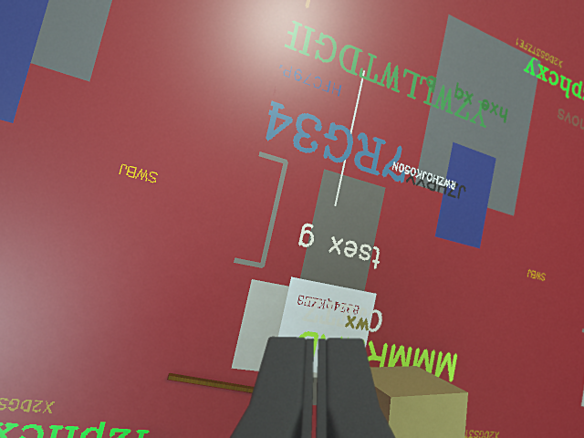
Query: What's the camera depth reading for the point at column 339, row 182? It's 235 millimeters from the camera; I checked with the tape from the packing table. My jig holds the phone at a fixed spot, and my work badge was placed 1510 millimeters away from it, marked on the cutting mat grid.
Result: 235 millimeters
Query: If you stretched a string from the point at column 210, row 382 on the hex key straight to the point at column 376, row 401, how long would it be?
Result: 131 millimeters
